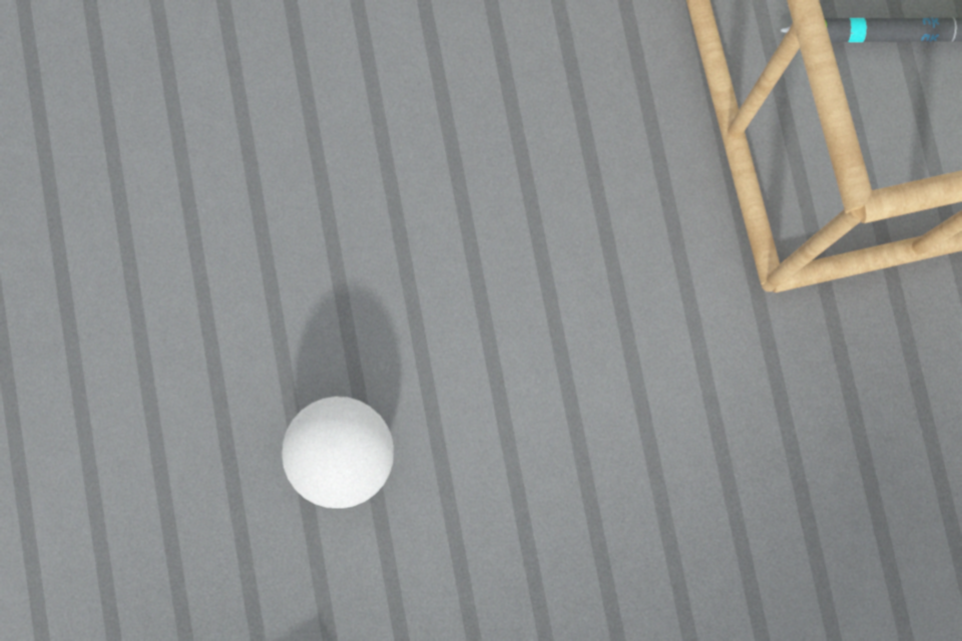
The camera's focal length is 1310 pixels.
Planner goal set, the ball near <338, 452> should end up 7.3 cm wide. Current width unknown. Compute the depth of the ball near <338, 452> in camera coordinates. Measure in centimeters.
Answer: approximately 39.6 cm
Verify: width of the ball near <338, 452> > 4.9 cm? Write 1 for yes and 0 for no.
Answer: 0
